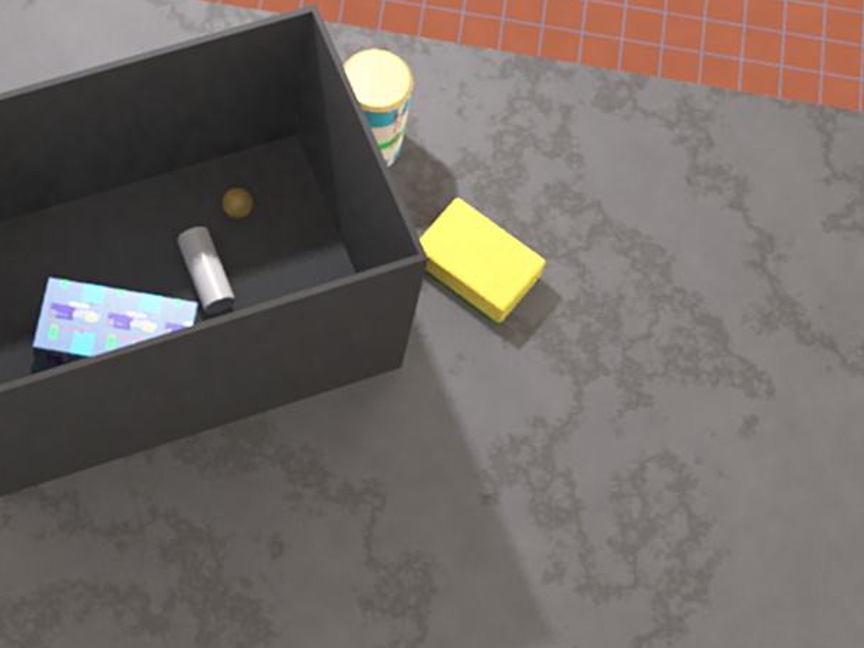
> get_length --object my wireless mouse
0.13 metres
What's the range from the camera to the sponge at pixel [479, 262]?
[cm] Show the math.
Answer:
Physical size ≈ 10.5 cm
Edge pixels: (431, 227), (523, 295)
Apparent size = √((523 - 431)² + (295 - 227)²) = 114 px
Focal length ≈ 2380 px
Distance = focal length · physical size / apparent size = 2380 · 10.5 / 114 = 219.2 cm
